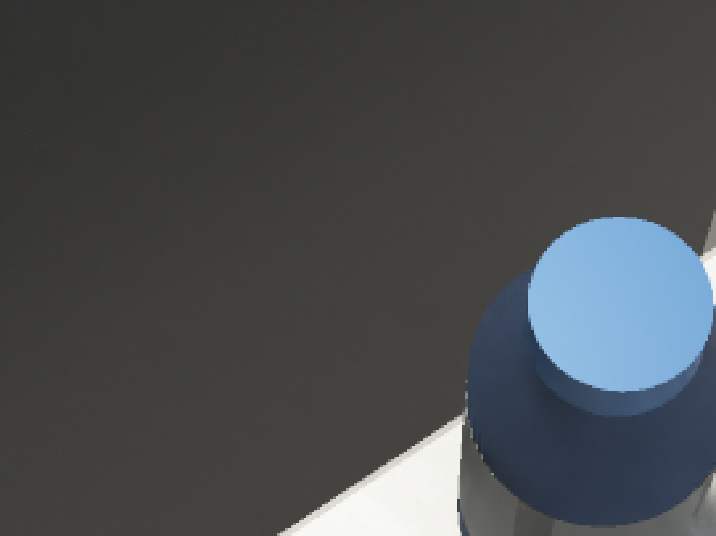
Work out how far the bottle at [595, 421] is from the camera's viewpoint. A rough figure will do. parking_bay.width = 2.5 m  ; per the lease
roughly 0.46 m
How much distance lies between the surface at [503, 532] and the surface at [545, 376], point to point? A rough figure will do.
roughly 0.07 m
